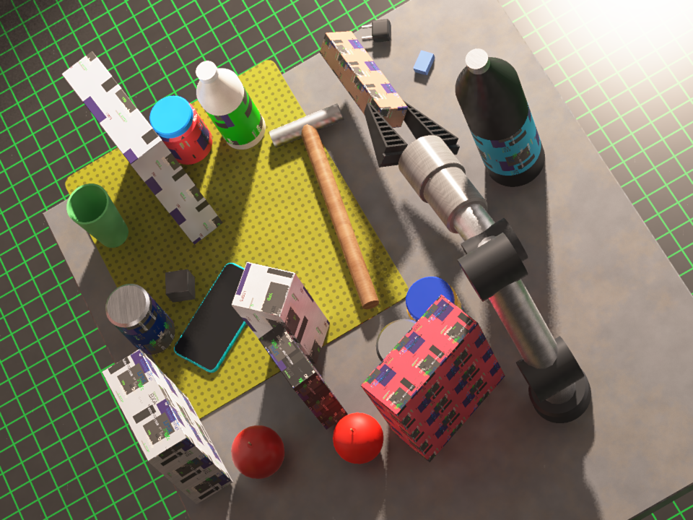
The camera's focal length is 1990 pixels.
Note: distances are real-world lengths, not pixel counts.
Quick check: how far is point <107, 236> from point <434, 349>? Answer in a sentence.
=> Point <107, 236> and point <434, 349> are 2 feet apart.
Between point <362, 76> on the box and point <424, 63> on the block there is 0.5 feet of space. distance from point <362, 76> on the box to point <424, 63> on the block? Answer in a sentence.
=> A straight line from point <362, 76> on the box to point <424, 63> on the block would be 0.5 feet long.
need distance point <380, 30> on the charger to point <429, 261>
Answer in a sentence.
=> The distance from point <380, 30> on the charger to point <429, 261> is 1.3 feet.
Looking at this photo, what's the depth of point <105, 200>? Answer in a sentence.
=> Along the camera's viewing axis, point <105, 200> is 10.4 feet out.
